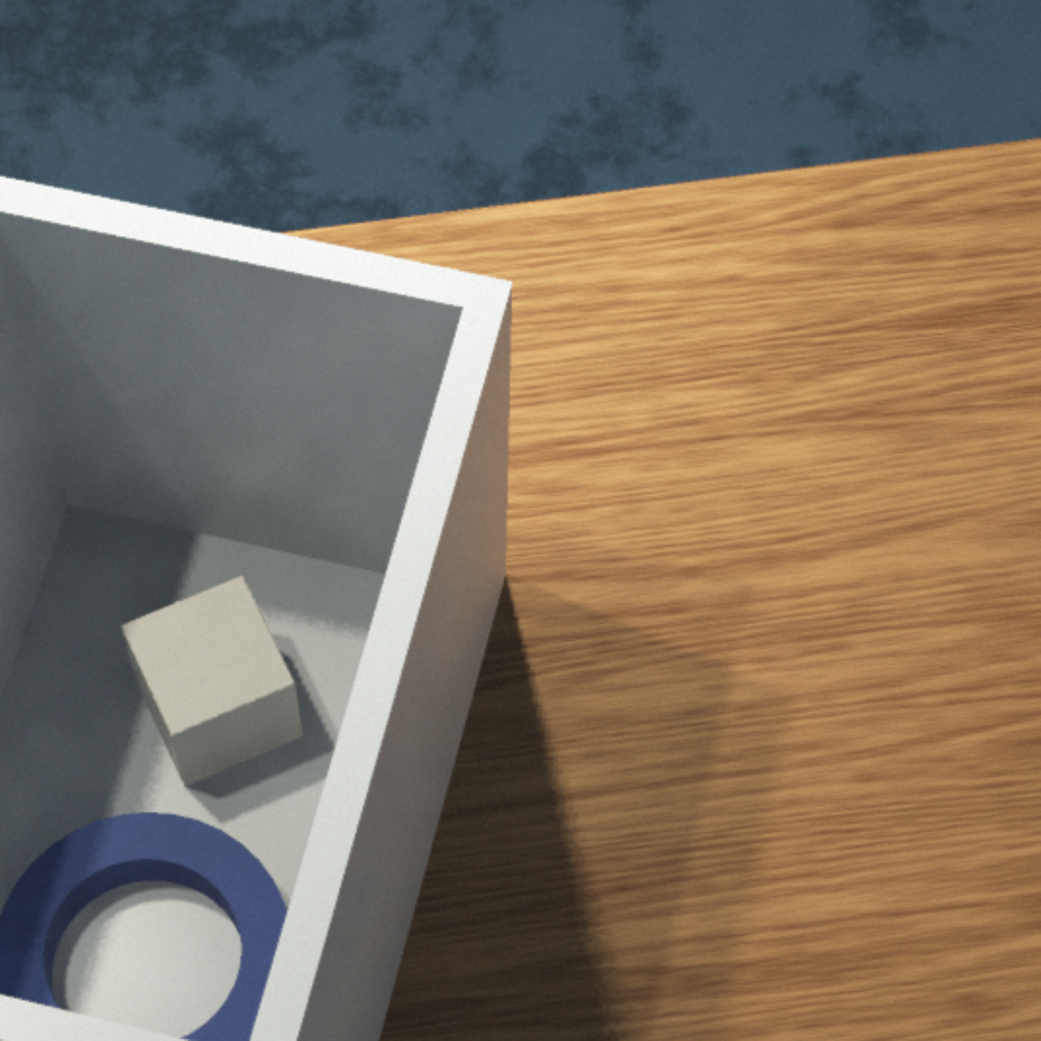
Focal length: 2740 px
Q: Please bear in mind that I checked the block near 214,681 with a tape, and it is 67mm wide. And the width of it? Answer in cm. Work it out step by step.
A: Actual size ~ 6.7 cm (from the question)
Answer: 6.7 cm
